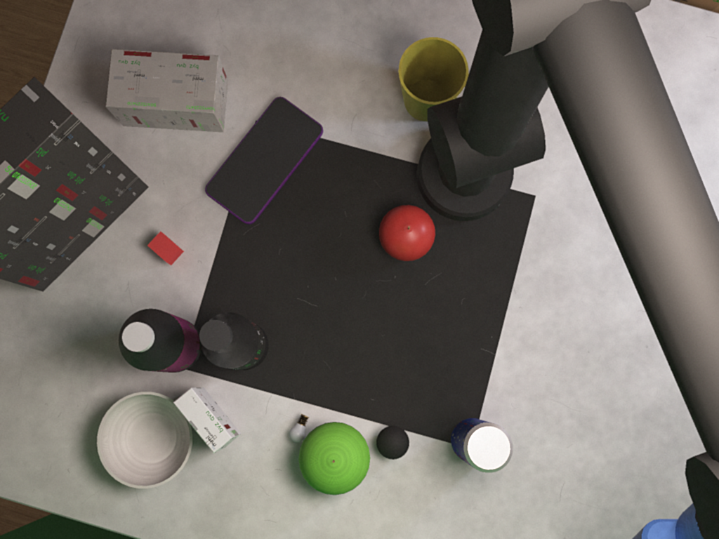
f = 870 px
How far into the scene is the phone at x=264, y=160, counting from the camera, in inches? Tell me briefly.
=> Roughly 43.4 inches from the viewpoint.
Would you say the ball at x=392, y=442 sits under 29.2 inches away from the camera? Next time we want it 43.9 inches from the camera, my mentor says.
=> no
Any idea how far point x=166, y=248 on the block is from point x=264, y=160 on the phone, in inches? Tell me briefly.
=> approx 6.5 inches
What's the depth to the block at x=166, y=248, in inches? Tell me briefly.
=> Approximately 42.2 inches.
